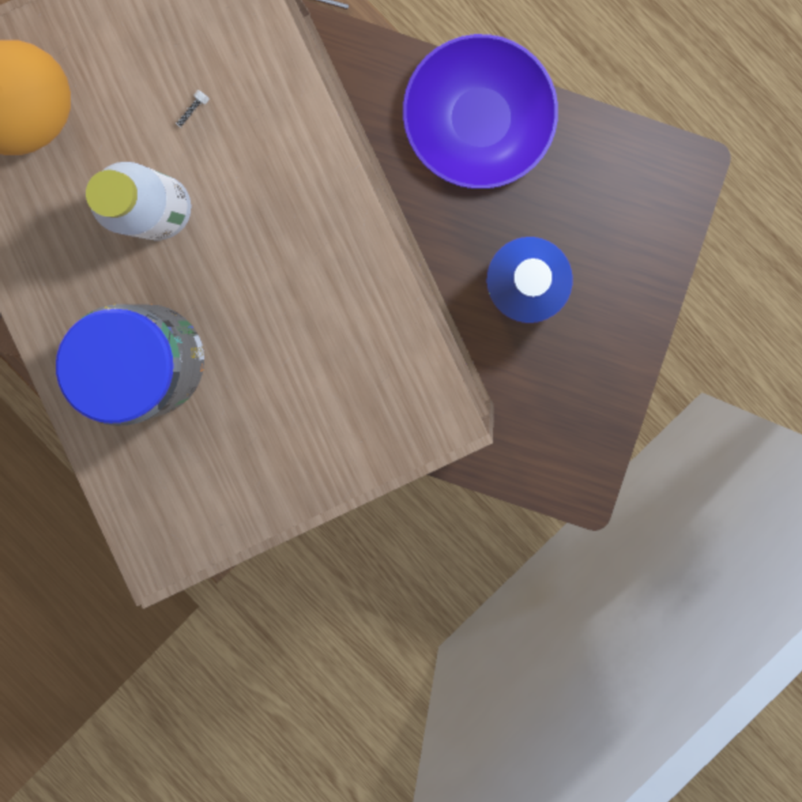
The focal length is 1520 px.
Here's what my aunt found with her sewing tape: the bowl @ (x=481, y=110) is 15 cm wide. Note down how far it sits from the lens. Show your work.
Actual size = 15.0 cm (as stated)
Edges: (426, 56), (534, 164)
Size in the image = √((534 − 426)² + (164 − 56)²) = 153 px
Distance from the camera = focal length × actual size ÷ size in the image = 1520 × 15.0 ÷ 153 = 149.0 cm
